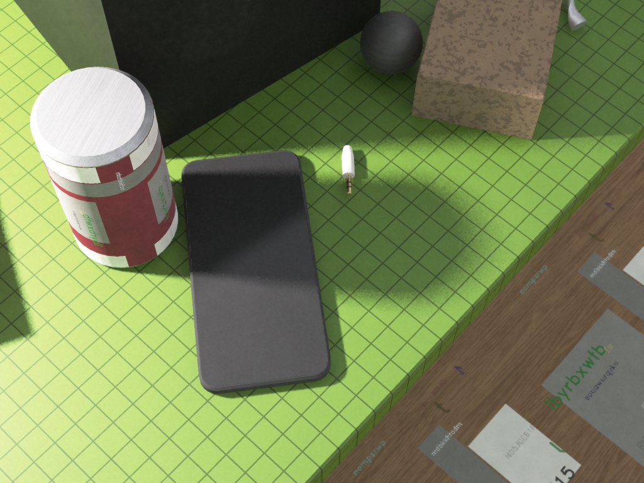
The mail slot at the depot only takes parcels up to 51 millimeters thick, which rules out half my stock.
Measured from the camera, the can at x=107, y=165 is 541 millimeters away.
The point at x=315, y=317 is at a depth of 619 millimeters.
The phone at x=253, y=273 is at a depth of 633 millimeters.
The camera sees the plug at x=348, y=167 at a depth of 671 millimeters.
